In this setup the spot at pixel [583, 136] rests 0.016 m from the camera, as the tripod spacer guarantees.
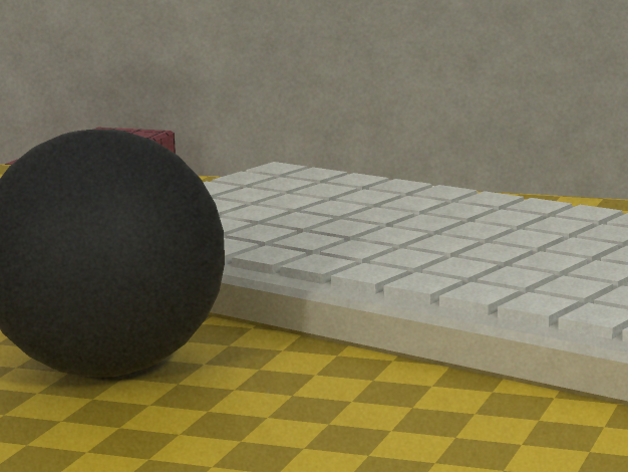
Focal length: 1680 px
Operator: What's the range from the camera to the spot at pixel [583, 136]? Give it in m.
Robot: Roughly 2.574 m. The 0.016 m figure must have the wrong number or unit.
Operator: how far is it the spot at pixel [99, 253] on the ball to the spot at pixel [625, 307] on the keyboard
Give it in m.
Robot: 0.14 m
